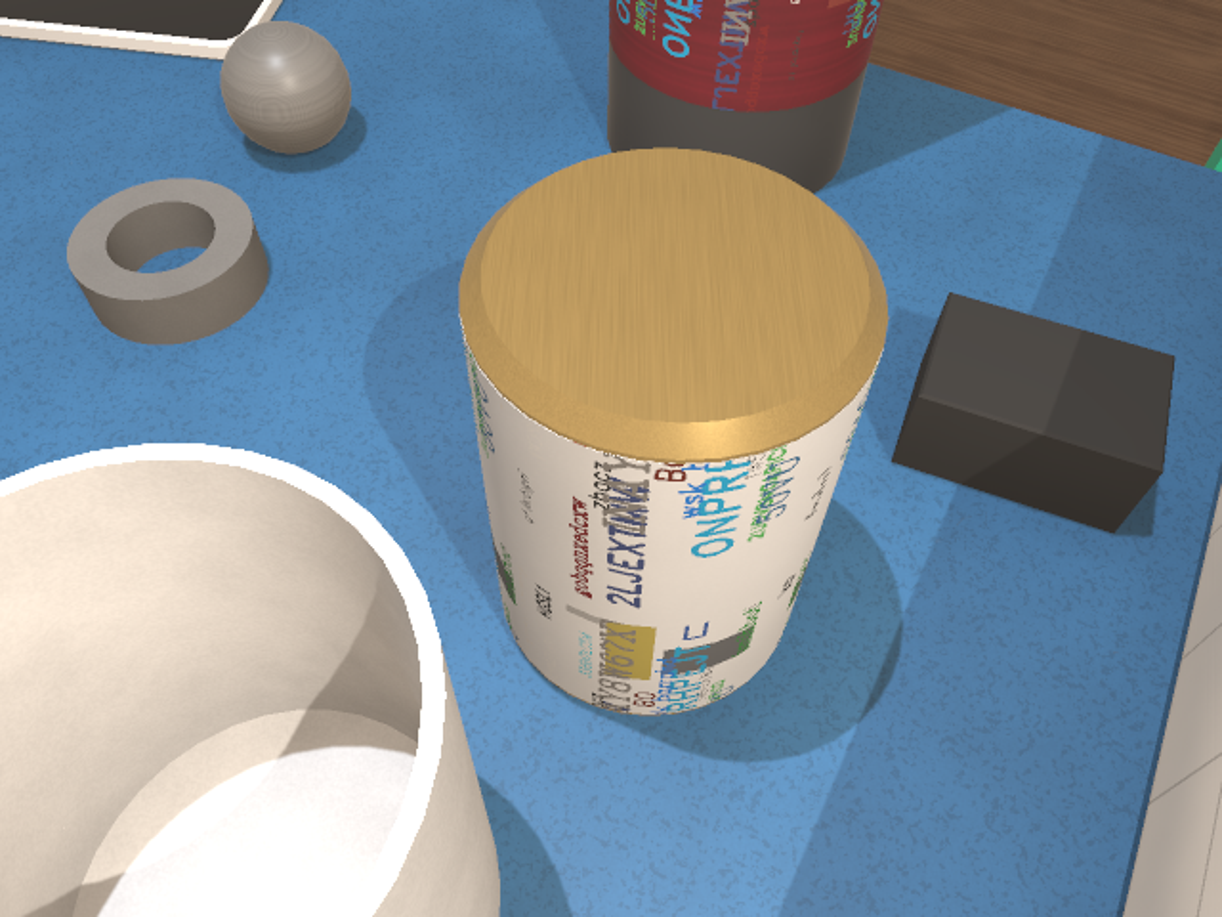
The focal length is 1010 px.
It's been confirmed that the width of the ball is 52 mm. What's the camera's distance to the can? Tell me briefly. Measured from the camera, the can is 195 mm away.
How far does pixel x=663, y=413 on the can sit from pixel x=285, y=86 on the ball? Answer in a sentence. Taking depth into account, pixel x=285, y=86 on the ball and pixel x=663, y=413 on the can are 302 mm apart.
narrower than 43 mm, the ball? no
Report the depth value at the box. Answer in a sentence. The distance between the lens and the box is 327 mm.
